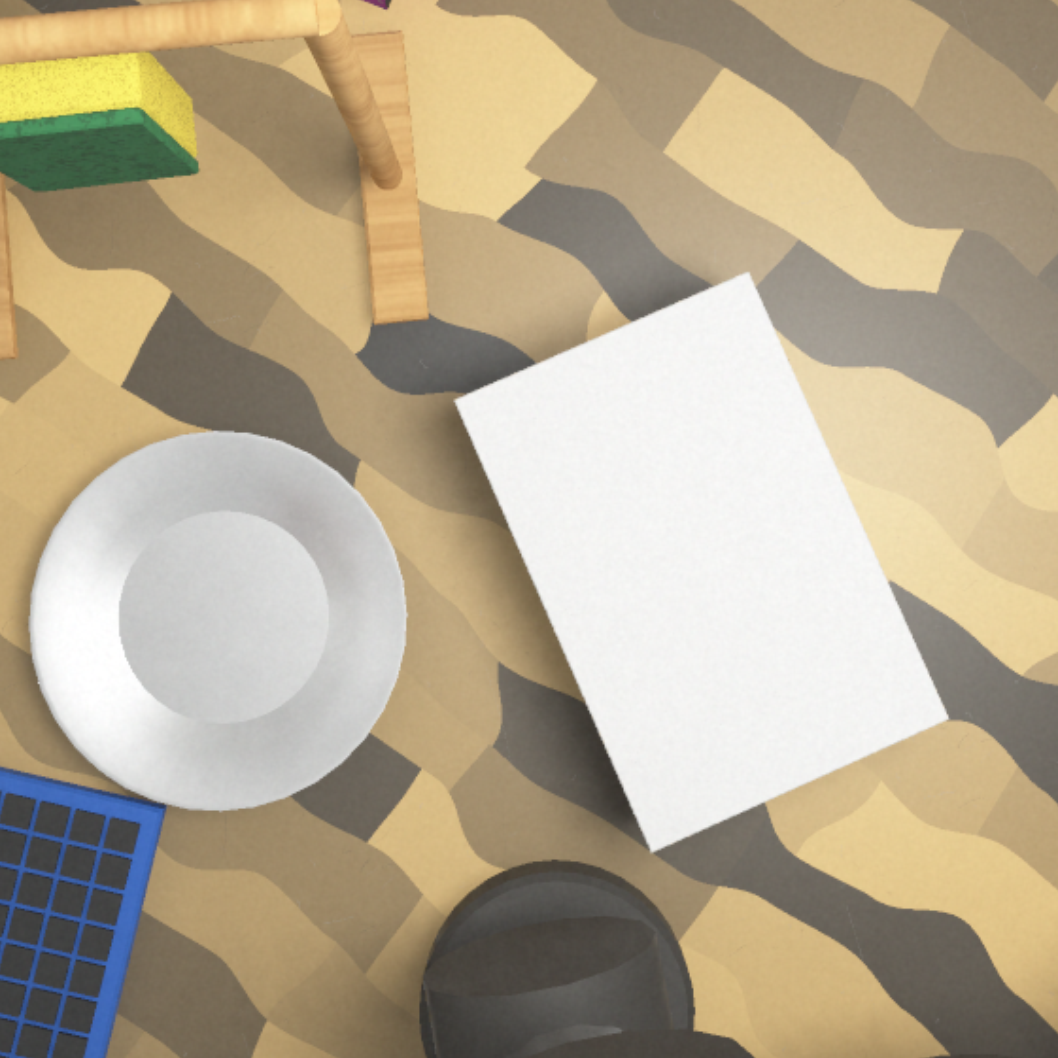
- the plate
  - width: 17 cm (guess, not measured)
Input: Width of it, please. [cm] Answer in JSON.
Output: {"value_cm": 19.9}
